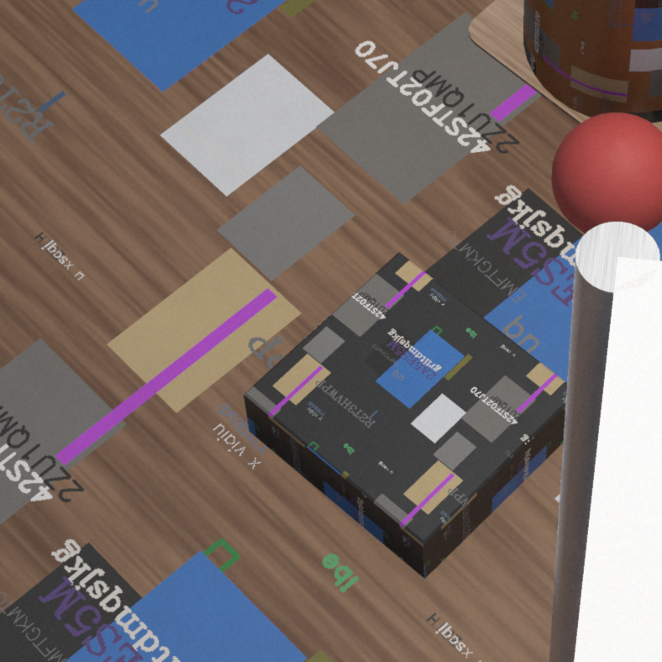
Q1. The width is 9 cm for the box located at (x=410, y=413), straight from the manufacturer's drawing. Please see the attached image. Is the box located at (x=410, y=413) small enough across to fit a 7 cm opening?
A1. Nope

